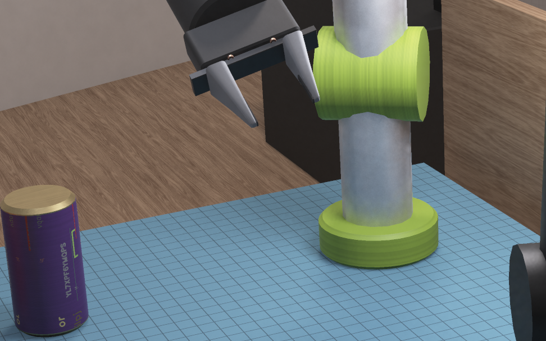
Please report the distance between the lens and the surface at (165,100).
It's 420.6 cm away.
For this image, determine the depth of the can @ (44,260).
About 132.7 cm.
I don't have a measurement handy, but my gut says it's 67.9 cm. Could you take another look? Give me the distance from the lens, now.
Depth: 132.7 cm.
